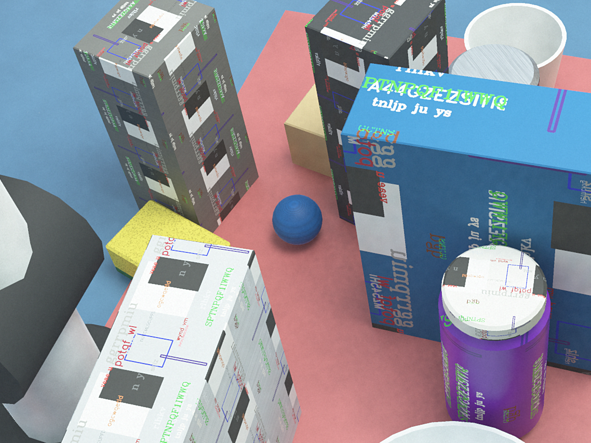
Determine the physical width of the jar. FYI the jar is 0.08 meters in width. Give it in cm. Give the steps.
True size = 8.0 cm (as stated)
There's nothing to calculate: the width is 8.0 cm.
